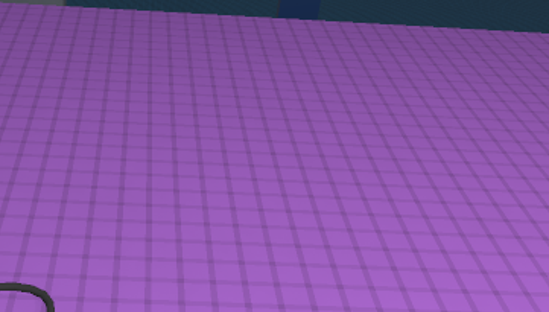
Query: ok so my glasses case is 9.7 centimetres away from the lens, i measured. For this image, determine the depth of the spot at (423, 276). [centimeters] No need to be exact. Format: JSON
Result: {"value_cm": 46}
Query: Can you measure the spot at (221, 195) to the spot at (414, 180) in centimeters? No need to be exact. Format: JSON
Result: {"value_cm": 16}
